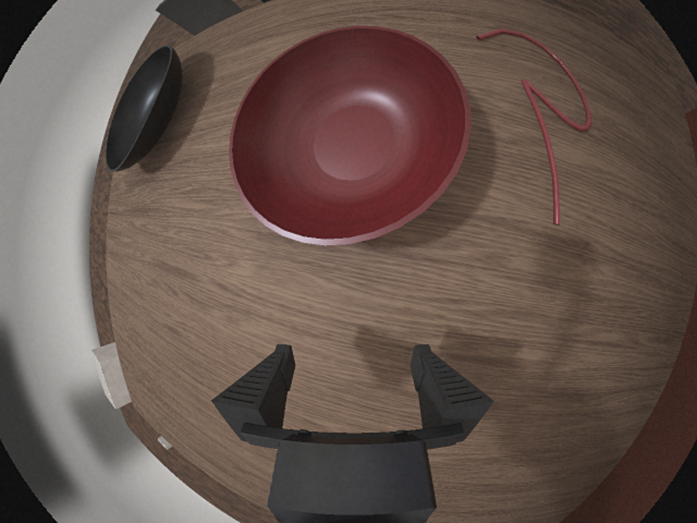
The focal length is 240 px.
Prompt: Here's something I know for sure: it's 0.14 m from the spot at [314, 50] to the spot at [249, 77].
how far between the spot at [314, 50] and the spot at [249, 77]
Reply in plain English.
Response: The spot at [314, 50] and the spot at [249, 77] are 0.14 m apart.

